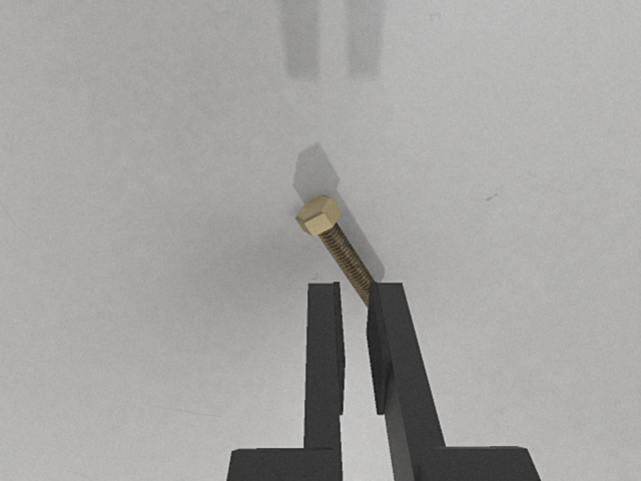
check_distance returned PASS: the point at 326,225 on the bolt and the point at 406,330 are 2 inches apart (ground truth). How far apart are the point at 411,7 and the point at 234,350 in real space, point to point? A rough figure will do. I get 6 inches.
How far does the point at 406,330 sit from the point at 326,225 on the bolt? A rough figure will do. Straight line: 2 inches.
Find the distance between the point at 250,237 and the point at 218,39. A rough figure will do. I get 3 inches.
